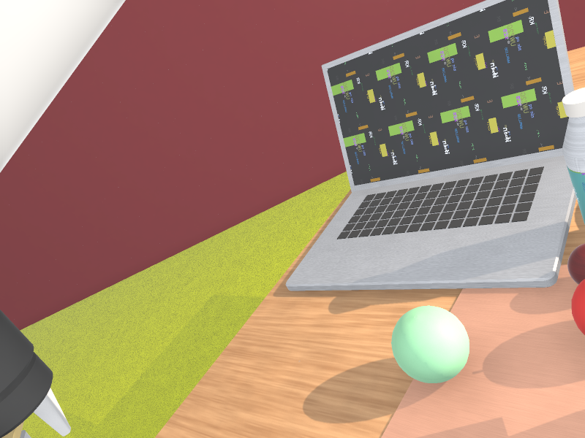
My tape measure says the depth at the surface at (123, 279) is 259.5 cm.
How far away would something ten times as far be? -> 2595 cm.
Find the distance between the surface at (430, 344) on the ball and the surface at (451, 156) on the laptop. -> Roughly 27.4 cm.
